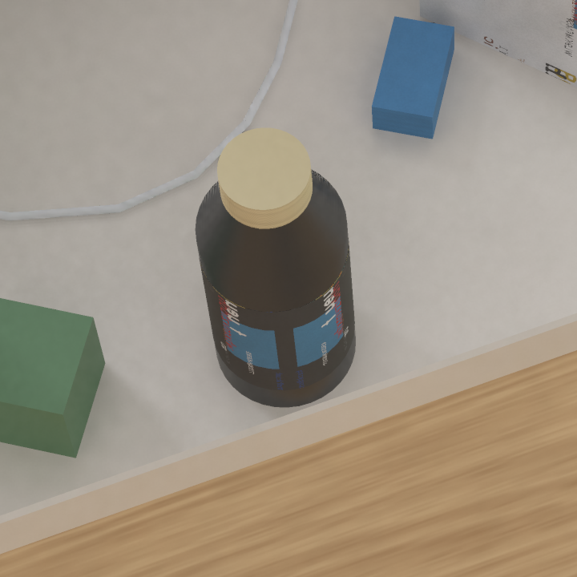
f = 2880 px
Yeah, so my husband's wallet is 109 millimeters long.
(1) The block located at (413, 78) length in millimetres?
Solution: 43 millimeters
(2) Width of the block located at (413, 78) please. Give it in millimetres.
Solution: 25 millimeters
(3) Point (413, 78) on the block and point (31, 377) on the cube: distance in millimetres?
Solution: 186 millimeters
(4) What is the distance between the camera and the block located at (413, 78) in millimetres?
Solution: 1066 millimeters
